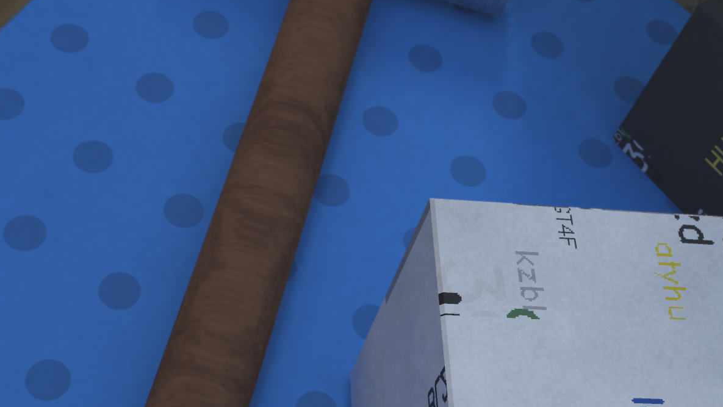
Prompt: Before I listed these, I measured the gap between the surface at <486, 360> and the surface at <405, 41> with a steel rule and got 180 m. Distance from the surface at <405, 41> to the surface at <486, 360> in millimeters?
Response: Roughly 183 mm. The 180 m figure must have the wrong number or unit.

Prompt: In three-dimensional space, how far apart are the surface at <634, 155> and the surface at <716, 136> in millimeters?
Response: 36 mm

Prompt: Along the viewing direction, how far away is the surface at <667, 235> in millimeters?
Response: 253 mm

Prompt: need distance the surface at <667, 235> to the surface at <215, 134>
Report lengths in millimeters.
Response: 153 mm

